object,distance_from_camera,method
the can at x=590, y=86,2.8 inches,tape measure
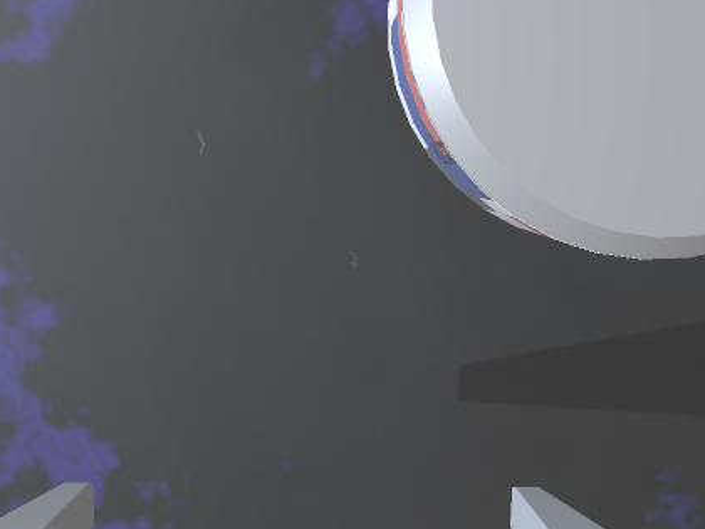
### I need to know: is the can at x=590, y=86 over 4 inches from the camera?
nope

